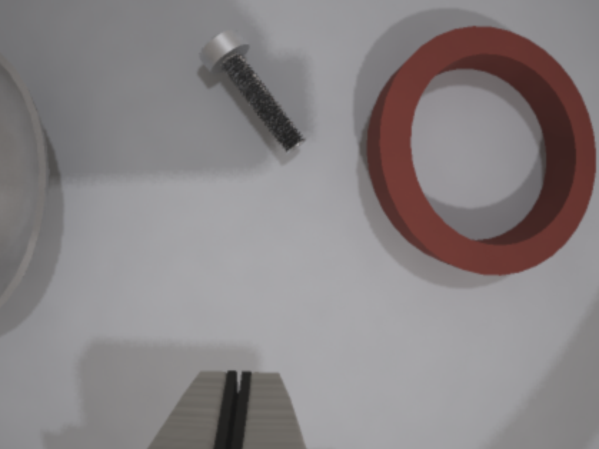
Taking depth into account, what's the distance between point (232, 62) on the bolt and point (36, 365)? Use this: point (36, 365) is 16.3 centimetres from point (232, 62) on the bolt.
Straight line: 16.3 centimetres.
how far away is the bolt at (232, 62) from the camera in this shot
The camera is 16.8 centimetres from the bolt at (232, 62).
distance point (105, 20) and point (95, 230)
Straight line: 9.4 centimetres.
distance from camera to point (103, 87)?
The camera is 17.8 centimetres from point (103, 87).
